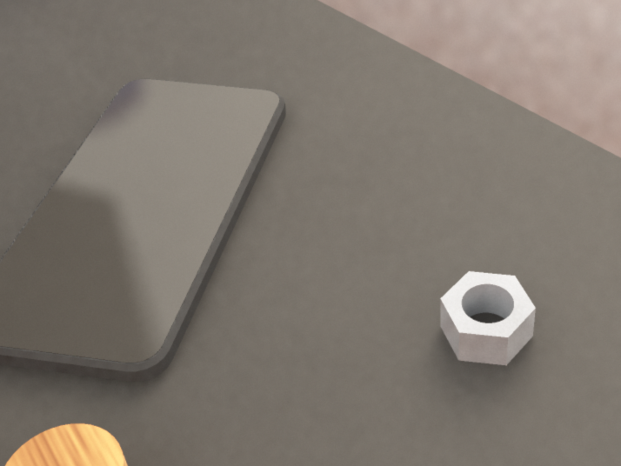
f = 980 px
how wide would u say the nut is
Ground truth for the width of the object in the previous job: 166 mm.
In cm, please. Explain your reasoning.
Distance from the camera ≈ 30.0 cm
Endpoints: (441, 313), (533, 322)
Apparent span = √((533 - 441)² + (322 - 313)²) = 92 px
Actual span = distance from the camera · apparent span / focal length = 30.0 · 92 / 980 = 2.8 cm
